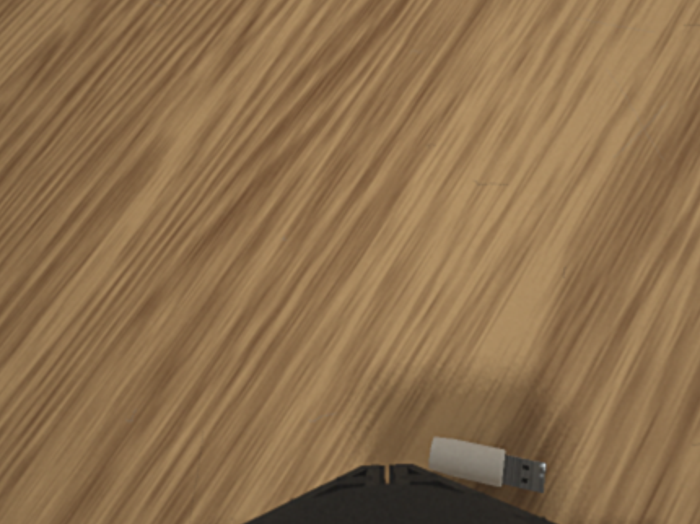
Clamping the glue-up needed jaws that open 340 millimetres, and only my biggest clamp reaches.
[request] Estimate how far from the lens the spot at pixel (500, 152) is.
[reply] Roughly 192 millimetres from the viewpoint.
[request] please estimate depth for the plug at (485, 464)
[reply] 150 millimetres or so.
